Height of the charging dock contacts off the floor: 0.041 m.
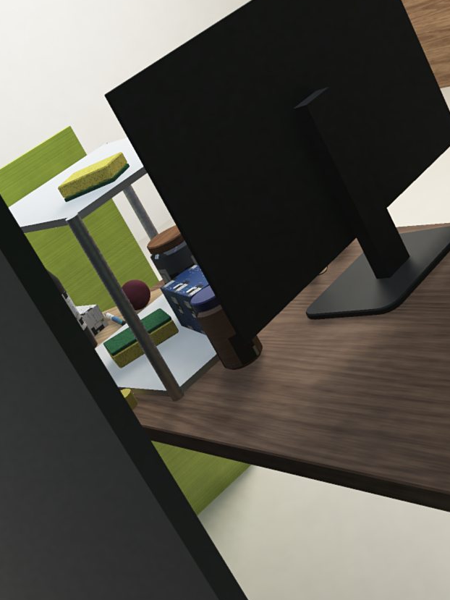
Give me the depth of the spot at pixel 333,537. approx. 2.05 m
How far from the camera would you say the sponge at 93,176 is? approx. 1.4 m
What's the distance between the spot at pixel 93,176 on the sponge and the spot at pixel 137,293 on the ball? approx. 0.45 m
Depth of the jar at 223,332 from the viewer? approx. 1.37 m
